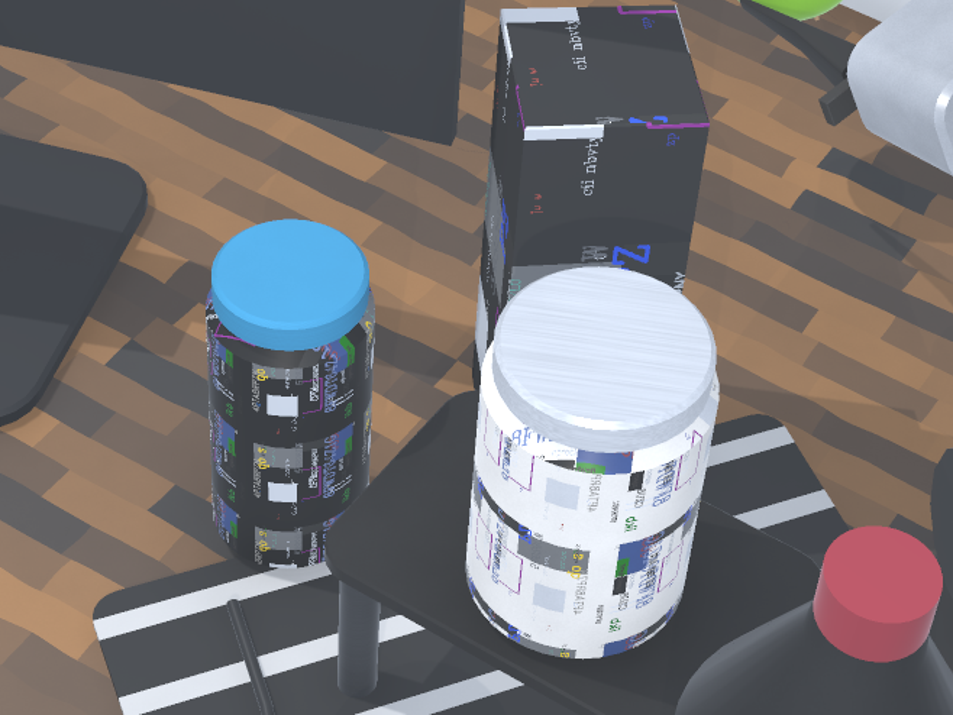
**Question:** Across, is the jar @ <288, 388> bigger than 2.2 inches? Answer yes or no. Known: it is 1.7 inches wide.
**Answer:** No

